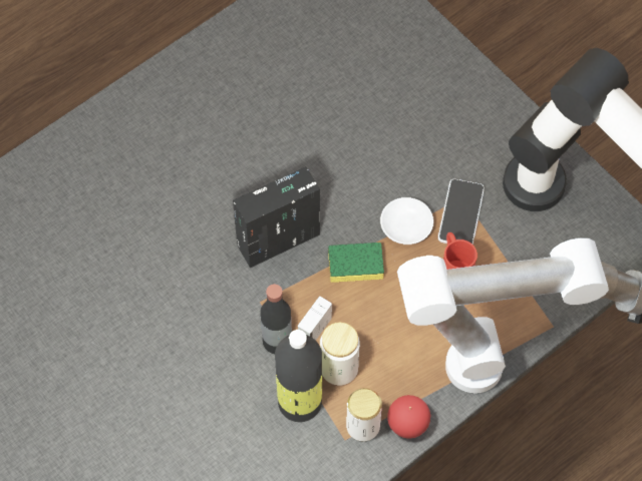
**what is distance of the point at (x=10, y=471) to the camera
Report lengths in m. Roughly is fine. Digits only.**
3.2

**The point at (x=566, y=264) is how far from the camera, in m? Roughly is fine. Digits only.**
3

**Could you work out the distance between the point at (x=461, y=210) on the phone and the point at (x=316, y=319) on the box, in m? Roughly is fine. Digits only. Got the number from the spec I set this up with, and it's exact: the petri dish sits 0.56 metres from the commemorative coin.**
0.4

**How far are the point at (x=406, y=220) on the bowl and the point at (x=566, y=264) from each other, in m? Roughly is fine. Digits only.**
0.5

